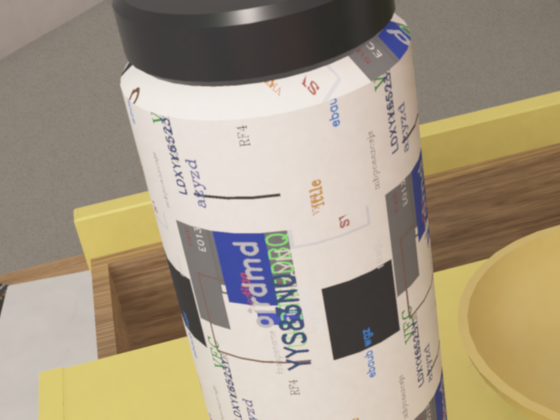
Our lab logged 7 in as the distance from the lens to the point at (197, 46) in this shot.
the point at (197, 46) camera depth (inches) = 7
